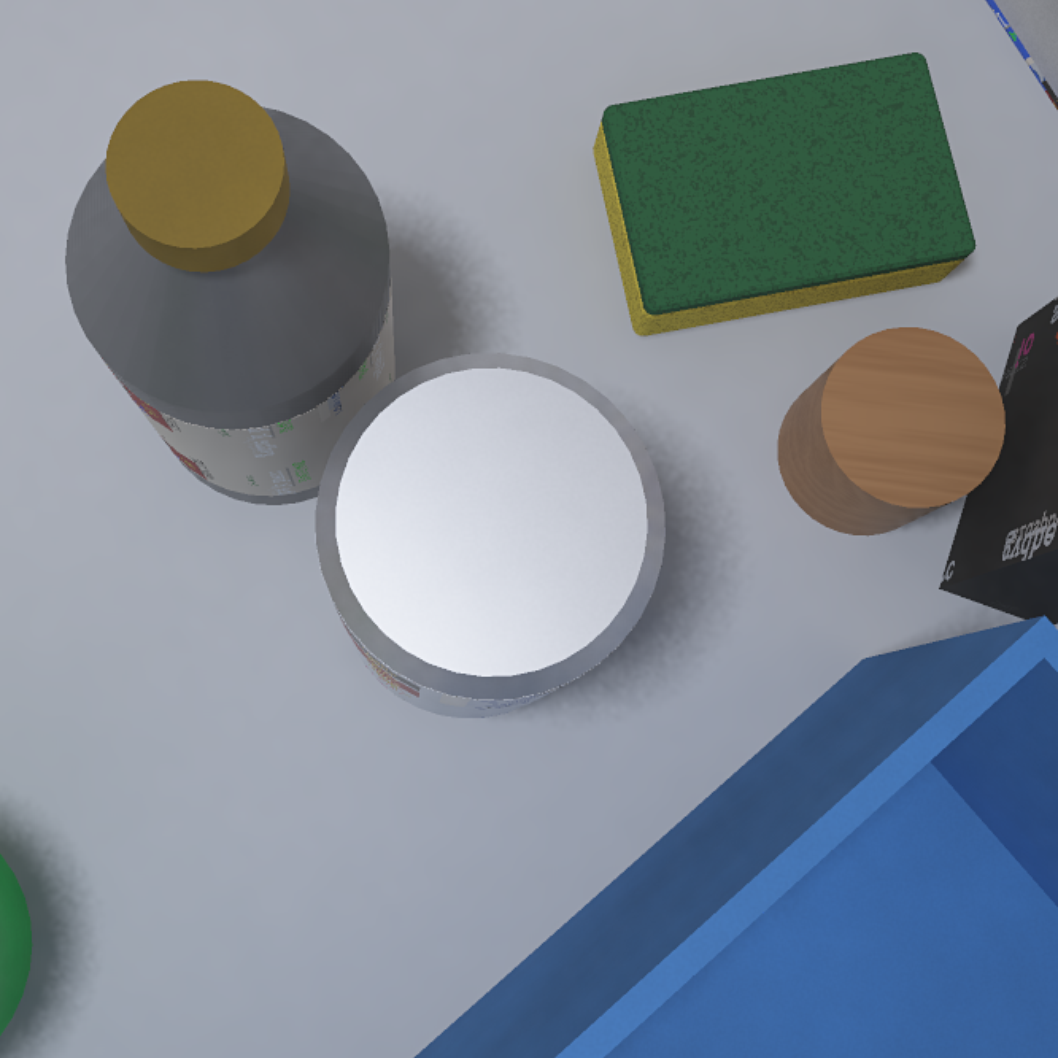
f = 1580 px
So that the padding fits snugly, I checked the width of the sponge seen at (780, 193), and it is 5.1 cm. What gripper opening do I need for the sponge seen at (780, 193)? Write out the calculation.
Actual size ≈ 5.1 cm (from the question)
So the width is 5.1 cm.
